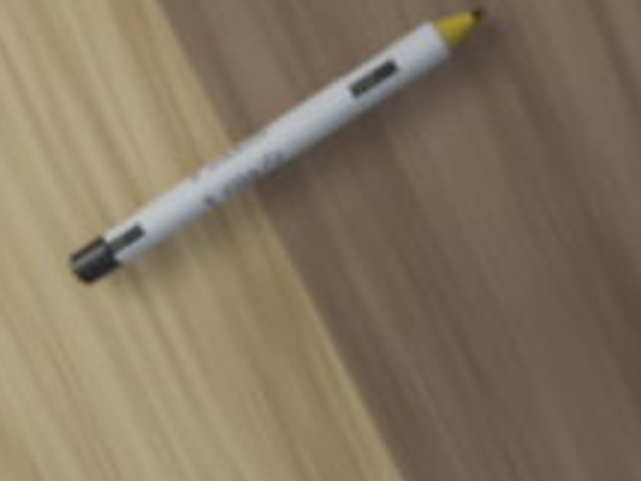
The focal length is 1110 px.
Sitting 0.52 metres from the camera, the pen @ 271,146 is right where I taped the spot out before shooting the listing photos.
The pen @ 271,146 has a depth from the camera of 0.52 metres.
